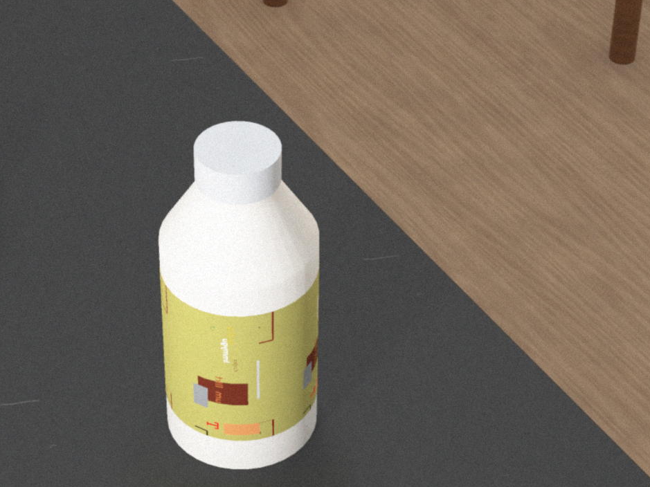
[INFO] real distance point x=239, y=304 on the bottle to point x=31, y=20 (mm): 322
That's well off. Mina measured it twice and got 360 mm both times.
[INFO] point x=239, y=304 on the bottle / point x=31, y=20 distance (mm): 360
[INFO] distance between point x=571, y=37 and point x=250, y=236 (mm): 1755
